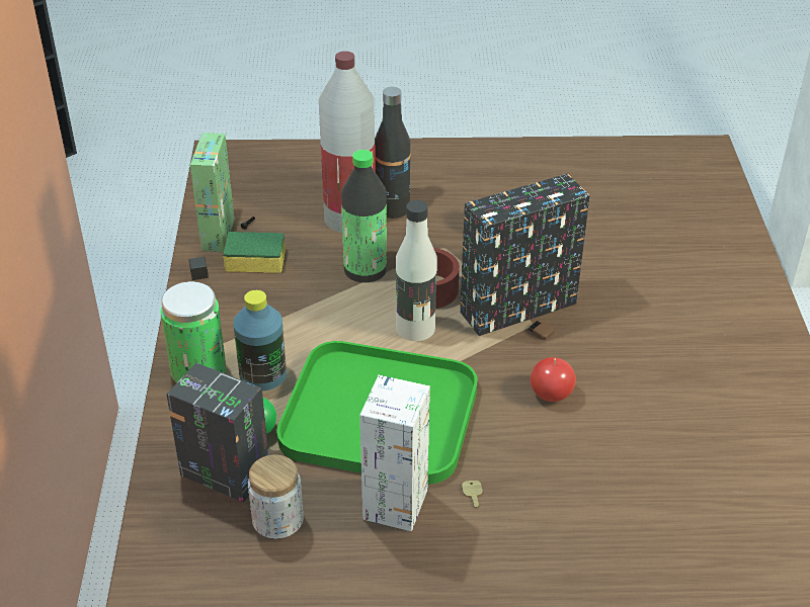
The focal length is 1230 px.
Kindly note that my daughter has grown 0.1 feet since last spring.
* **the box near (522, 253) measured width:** 0.6 feet
